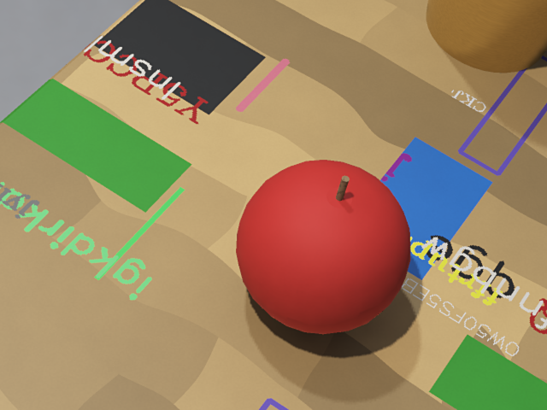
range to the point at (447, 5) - 536 millimeters
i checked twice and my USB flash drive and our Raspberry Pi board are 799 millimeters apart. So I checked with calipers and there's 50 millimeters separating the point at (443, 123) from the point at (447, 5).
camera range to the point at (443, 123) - 534 millimeters
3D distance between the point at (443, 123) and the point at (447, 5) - 50 millimeters
